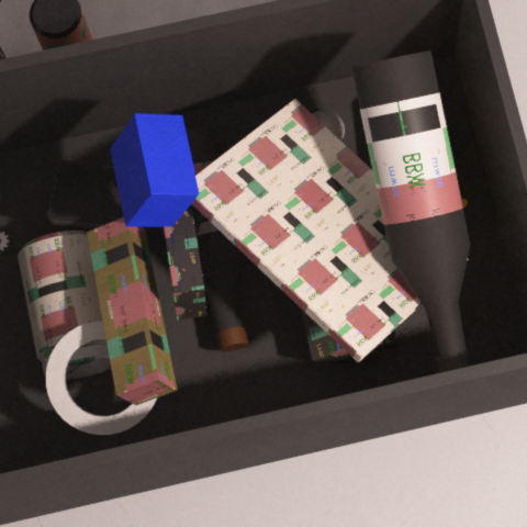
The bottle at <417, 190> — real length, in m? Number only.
0.3

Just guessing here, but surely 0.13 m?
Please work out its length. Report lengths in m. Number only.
0.3

